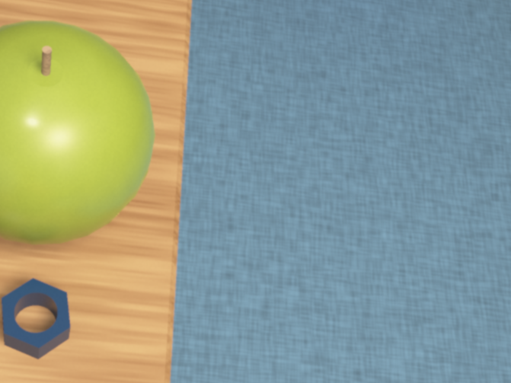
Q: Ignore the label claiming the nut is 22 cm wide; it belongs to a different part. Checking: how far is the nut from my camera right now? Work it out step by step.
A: True size ≈ 1.9 cm
Opposite edges: (2, 320), (68, 316)
Size in pixels = √((68 − 2)² + (320 − 316)²) = 66 px
Focal length ≈ 960 px
Distance from the camera = focal length × true size ÷ size in pixels = 960 × 1.9 ÷ 66 = 27.6 cm
